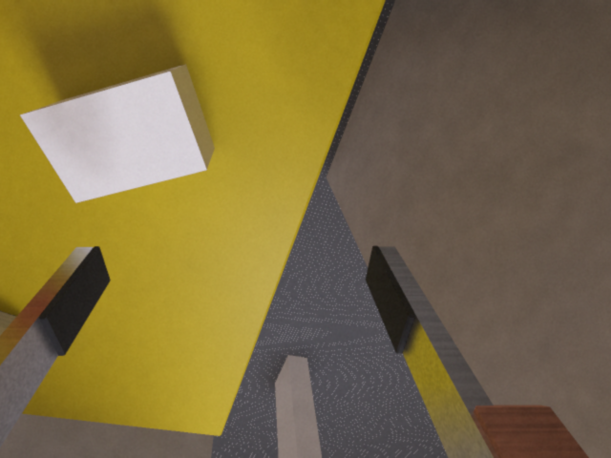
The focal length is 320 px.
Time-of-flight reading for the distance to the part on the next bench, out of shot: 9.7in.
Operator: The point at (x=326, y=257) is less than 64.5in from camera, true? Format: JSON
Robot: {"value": true}
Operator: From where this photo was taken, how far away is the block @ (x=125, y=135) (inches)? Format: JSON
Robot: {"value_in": 5.2}
